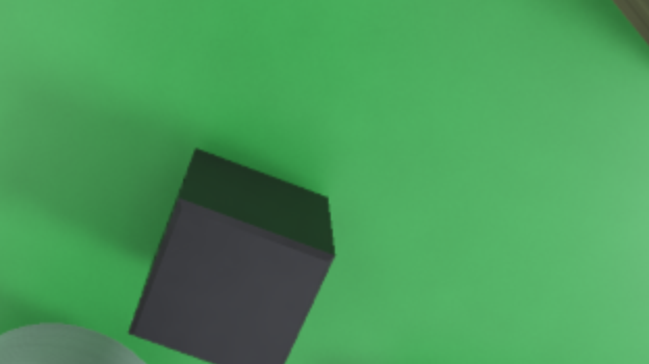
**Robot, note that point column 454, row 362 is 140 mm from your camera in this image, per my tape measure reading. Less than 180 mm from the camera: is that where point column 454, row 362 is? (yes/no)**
Yes

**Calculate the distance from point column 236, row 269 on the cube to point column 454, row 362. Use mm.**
50

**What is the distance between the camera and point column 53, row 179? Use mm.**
125

